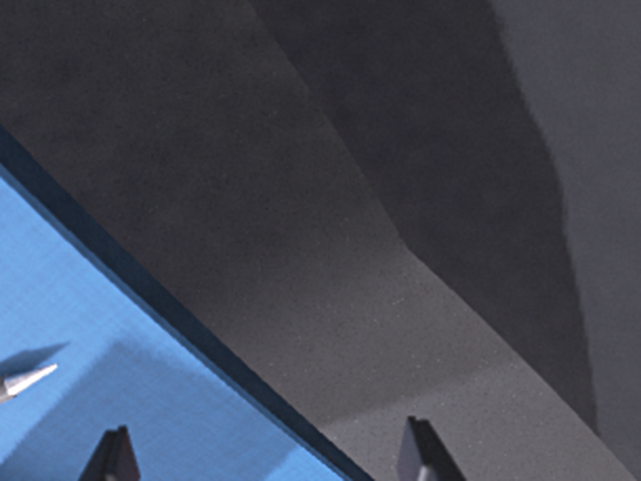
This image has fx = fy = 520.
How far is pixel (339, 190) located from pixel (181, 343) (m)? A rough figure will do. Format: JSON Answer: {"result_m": 0.92}
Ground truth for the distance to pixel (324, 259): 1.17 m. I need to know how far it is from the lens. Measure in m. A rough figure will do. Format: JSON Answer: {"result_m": 1.17}
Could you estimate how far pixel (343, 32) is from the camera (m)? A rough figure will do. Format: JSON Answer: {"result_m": 0.59}
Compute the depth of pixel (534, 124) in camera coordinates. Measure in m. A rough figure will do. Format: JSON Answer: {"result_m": 0.37}
